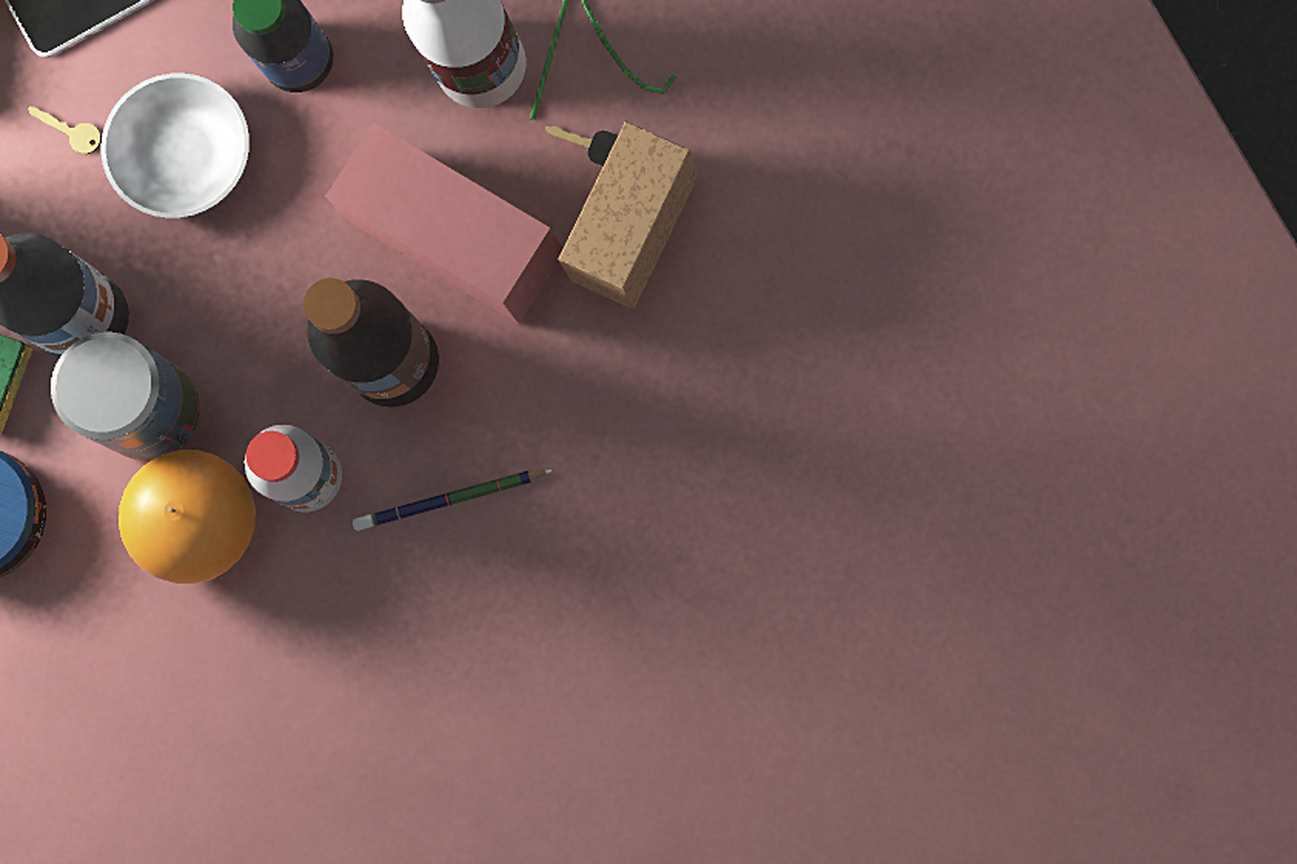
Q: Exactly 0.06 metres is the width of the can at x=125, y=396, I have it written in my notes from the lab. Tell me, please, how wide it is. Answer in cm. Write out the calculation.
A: Physical size = 6.0 cm (given)
There's nothing to calculate: the width is 6.0 cm.
